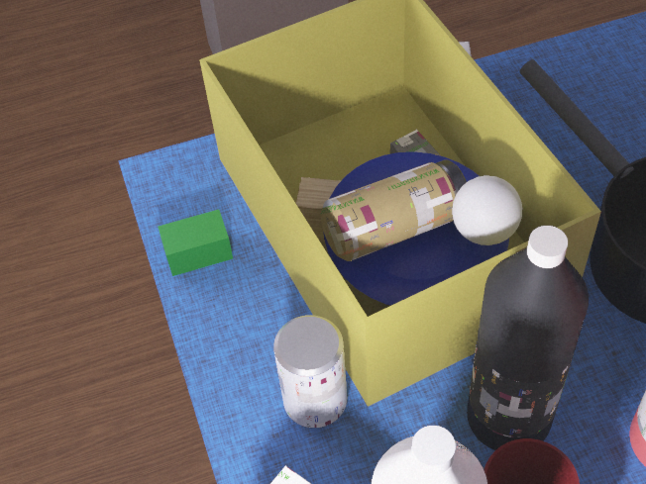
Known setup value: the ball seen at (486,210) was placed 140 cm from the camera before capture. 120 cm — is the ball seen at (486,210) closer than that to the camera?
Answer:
No.
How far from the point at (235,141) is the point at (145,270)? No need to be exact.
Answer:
Approximately 166 cm.
